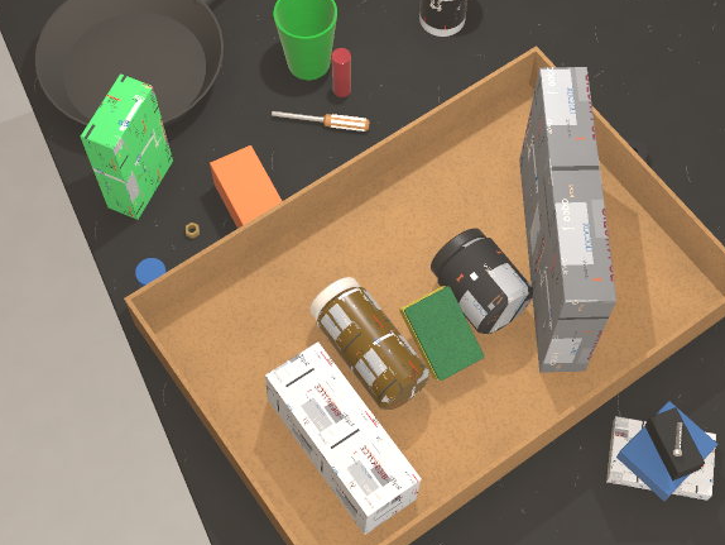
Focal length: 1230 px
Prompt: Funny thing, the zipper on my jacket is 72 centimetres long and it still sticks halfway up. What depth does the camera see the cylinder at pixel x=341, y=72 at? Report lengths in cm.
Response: 156 centimetres

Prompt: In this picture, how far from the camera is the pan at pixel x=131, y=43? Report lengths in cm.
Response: 164 centimetres

